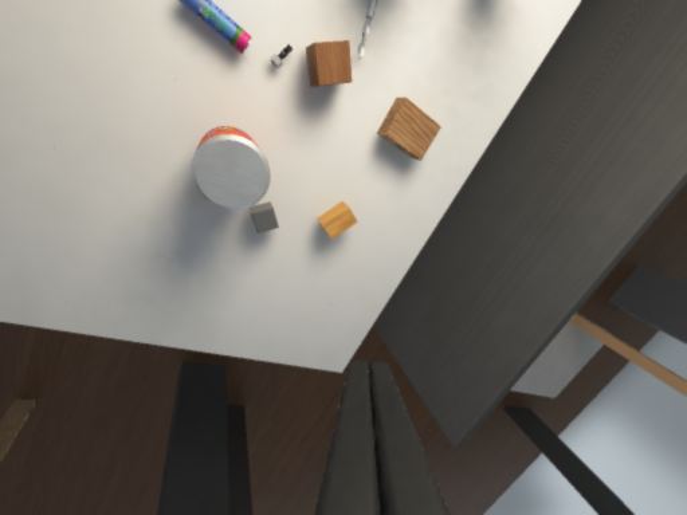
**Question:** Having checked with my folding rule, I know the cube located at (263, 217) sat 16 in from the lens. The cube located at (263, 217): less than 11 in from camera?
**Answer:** no

